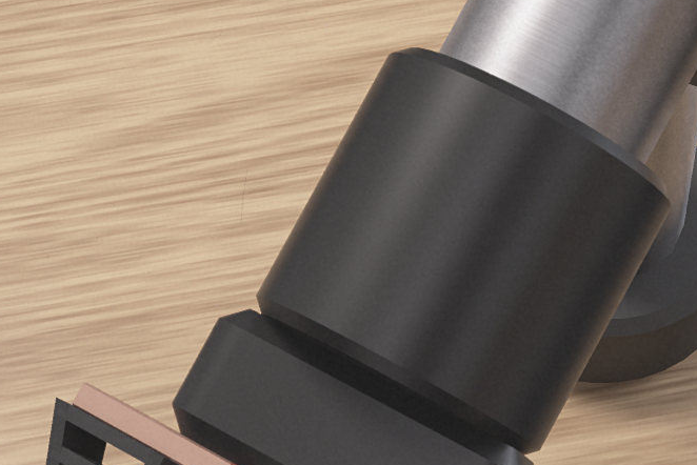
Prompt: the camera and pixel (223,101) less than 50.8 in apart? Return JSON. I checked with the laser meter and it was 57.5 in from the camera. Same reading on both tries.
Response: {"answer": false}

